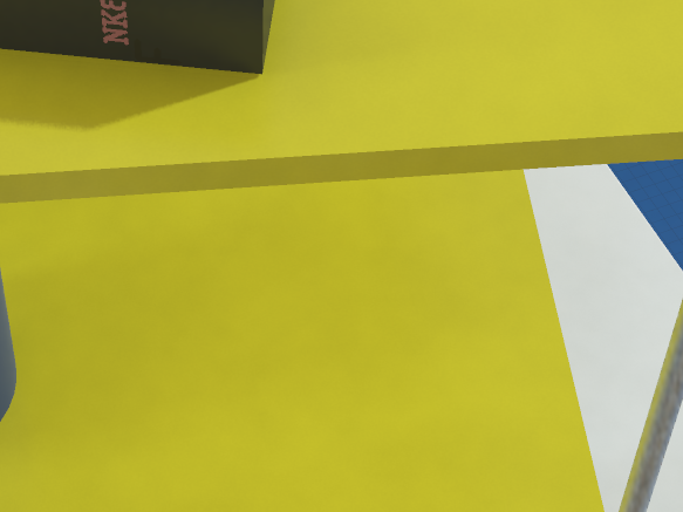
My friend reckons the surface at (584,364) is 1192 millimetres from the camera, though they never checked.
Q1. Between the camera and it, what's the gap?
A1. ~997 millimetres.

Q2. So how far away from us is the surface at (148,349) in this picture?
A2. ~704 millimetres.

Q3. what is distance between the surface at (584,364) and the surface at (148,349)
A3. ~356 millimetres.

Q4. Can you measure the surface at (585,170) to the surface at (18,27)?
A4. ~642 millimetres.

